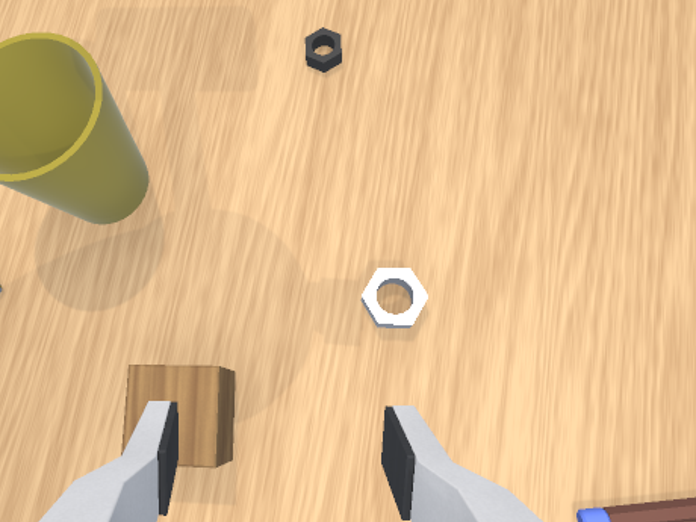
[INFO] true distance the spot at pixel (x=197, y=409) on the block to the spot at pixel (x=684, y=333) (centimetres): 21
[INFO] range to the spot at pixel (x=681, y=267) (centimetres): 29
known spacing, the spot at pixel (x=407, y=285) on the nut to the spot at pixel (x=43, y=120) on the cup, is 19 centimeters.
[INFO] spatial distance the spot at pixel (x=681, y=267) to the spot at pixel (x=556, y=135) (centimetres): 8
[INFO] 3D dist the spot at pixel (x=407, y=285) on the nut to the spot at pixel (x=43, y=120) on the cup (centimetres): 19
